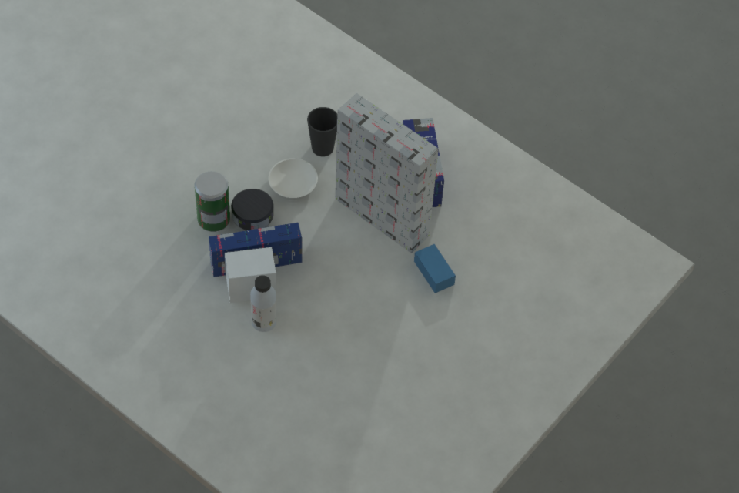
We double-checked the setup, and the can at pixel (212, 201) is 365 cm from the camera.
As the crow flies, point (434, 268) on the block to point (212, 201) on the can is 50 cm.
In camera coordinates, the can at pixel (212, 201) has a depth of 365 cm.
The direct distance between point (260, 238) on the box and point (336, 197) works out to 25 cm.
